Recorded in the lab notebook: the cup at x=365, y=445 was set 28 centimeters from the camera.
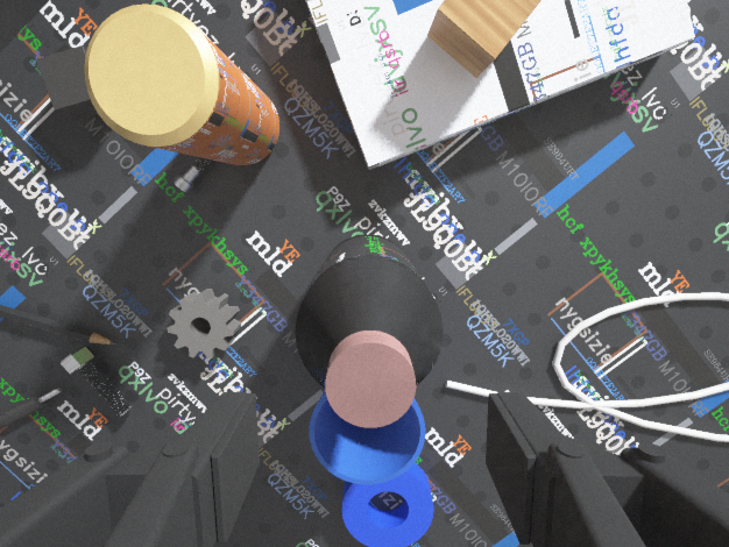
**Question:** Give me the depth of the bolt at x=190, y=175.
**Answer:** about 28.6 centimeters

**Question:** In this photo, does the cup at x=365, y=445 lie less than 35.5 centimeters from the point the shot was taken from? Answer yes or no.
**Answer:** yes

